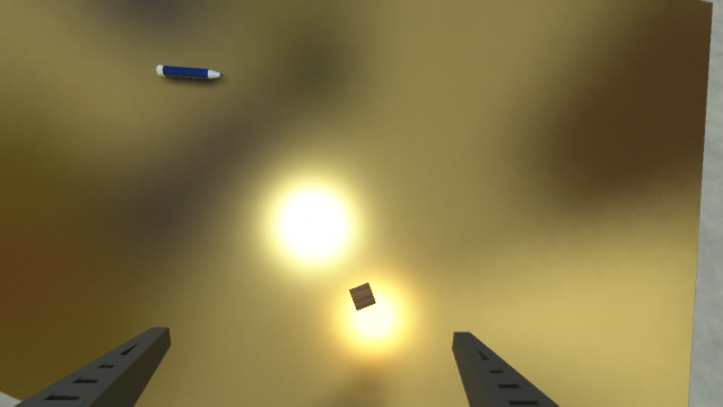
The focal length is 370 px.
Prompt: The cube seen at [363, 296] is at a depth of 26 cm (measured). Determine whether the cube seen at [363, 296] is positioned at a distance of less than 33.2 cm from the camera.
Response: Yes

